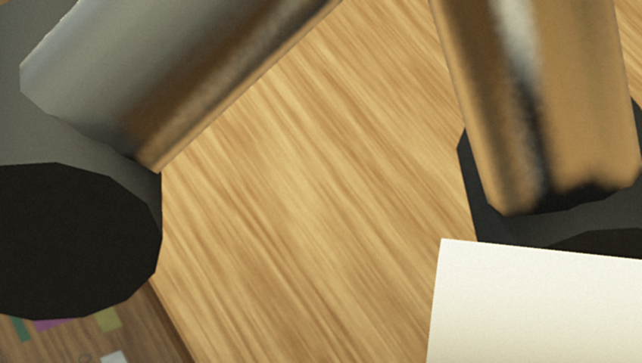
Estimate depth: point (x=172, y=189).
0.887 m.

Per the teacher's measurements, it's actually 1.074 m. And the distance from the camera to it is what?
The depth is 1.074 m.

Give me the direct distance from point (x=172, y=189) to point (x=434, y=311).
Straight line: 0.683 m.

